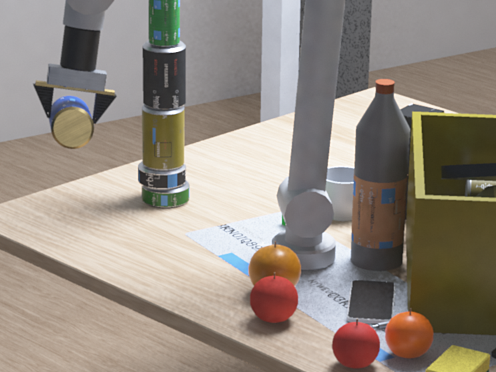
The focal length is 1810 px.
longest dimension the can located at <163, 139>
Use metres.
0.11

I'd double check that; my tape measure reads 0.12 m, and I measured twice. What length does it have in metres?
0.12

